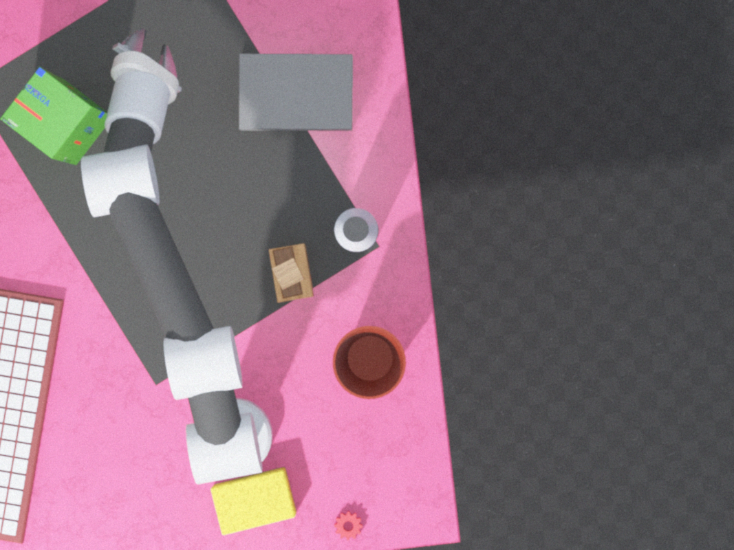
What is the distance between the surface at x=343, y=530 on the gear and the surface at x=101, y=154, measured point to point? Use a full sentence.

The direct distance between the surface at x=343, y=530 on the gear and the surface at x=101, y=154 works out to 0.56 meters.

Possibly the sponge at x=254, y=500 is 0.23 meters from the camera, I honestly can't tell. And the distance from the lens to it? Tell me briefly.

The sponge at x=254, y=500 sits 2.72 meters from the camera.

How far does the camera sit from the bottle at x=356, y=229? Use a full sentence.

Relative to the camera, the bottle at x=356, y=229 sits at a depth of 2.6 meters.

